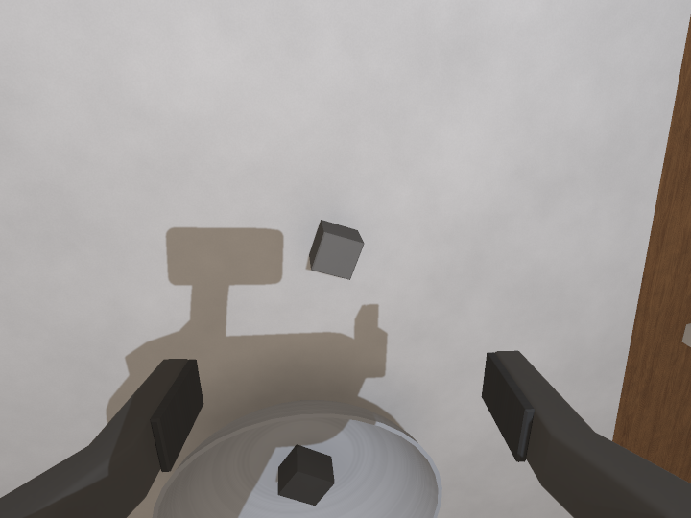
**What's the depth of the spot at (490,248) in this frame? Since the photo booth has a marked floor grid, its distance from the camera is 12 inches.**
12 inches

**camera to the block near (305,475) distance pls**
13.1 inches

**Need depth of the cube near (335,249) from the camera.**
10 inches

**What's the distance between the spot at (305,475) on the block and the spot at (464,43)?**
14.1 inches

